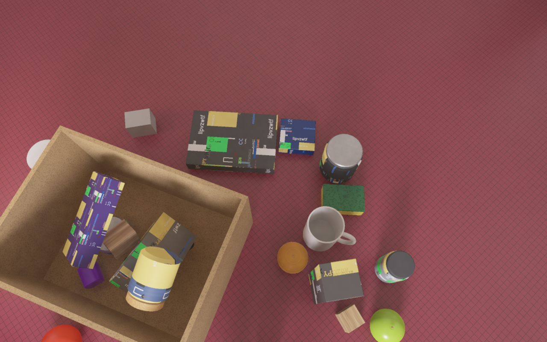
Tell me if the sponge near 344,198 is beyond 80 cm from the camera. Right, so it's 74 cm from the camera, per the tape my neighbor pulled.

no

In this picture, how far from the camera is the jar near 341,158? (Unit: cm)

approx. 70 cm

